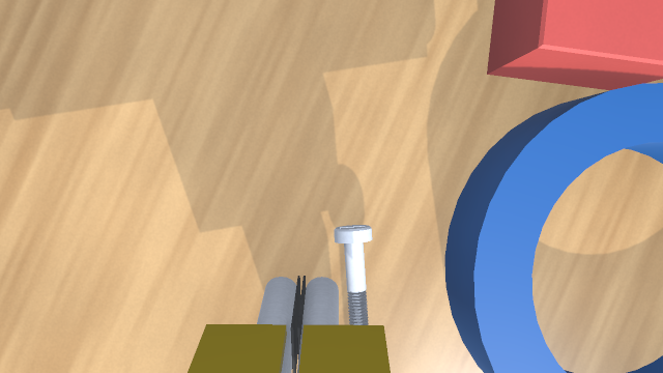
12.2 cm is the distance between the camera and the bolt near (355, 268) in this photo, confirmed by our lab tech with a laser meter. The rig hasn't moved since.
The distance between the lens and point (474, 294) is 11.1 cm.
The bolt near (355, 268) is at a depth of 12.2 cm.
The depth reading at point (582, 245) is 13.5 cm.
